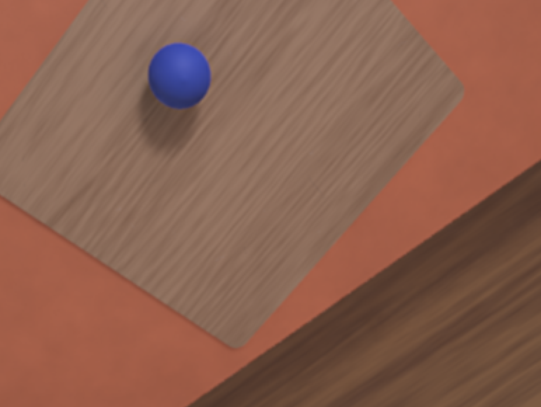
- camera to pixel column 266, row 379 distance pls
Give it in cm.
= 93
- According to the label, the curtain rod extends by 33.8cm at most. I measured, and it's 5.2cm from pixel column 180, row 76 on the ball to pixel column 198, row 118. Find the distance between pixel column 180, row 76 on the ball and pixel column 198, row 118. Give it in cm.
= 5.2
